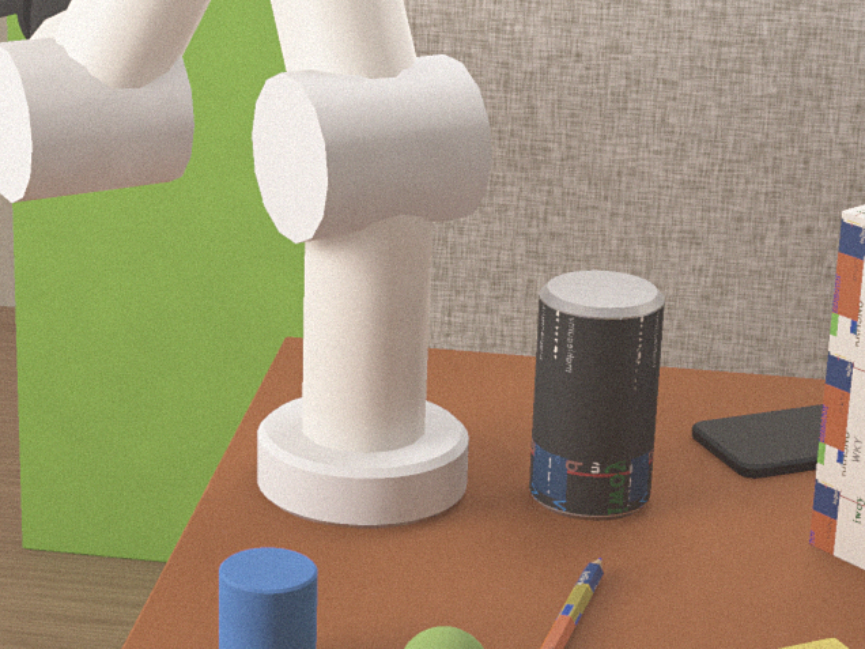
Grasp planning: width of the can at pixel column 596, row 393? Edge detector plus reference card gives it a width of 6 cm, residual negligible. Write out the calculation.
Real size = 6.0 cm (as stated)
There's nothing to calculate: the width is 6.0 cm.
